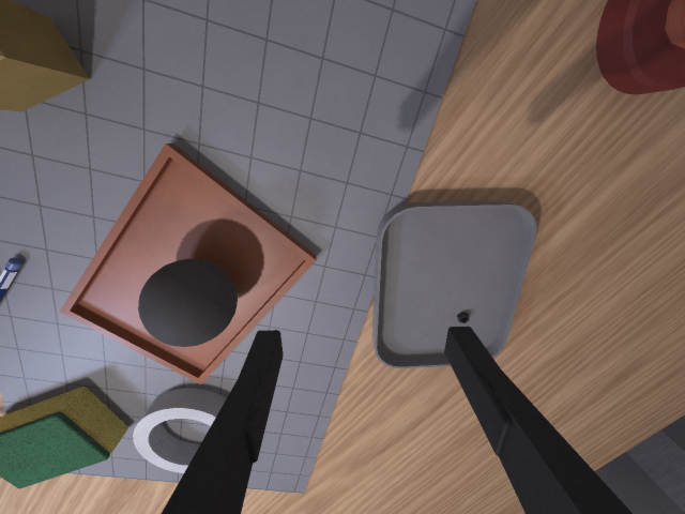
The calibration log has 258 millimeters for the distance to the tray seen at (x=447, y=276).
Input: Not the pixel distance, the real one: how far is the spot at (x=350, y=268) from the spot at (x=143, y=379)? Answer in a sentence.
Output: From the spot at (x=350, y=268) to the spot at (x=143, y=379) it is 248 millimeters.
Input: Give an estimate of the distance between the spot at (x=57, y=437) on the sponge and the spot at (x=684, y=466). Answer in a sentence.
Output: A straight line from the spot at (x=57, y=437) on the sponge to the spot at (x=684, y=466) would be 1452 millimeters long.
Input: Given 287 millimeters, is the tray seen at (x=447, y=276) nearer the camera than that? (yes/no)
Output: Yes.
